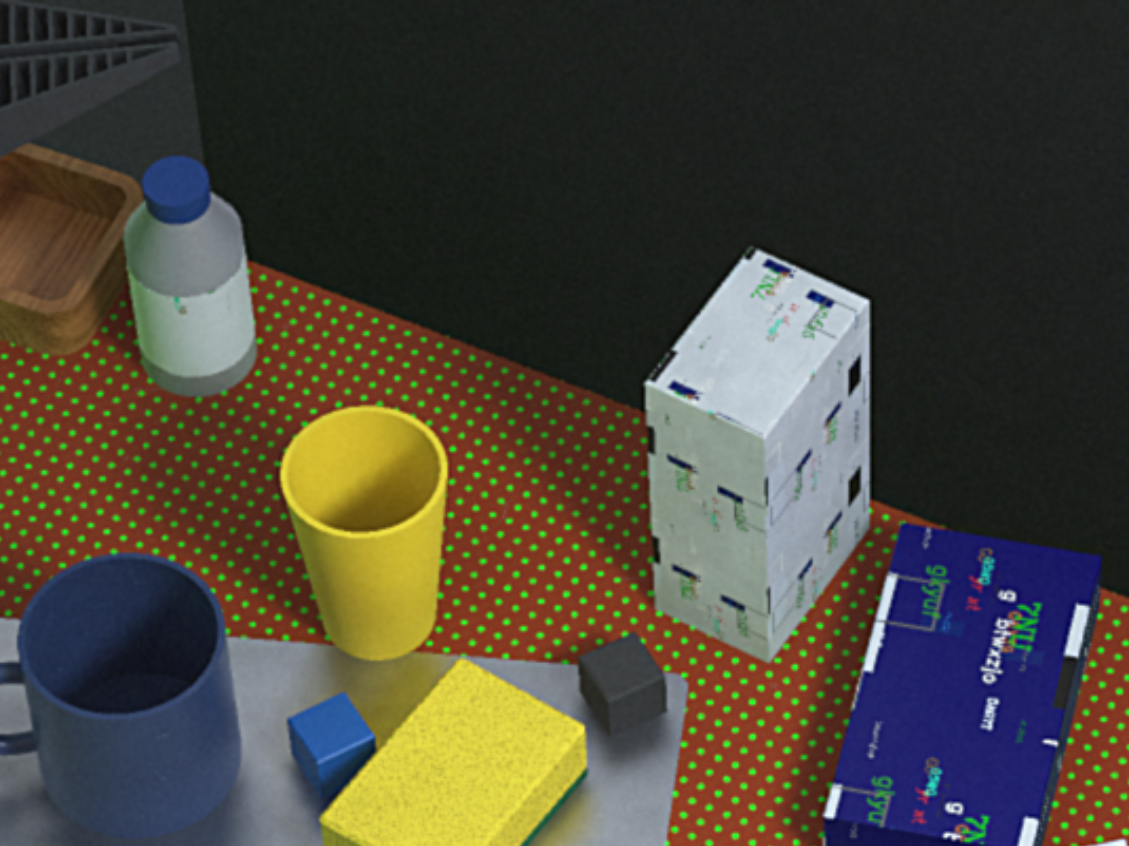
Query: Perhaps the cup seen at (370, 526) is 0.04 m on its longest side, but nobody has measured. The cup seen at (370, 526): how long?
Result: 0.12 m
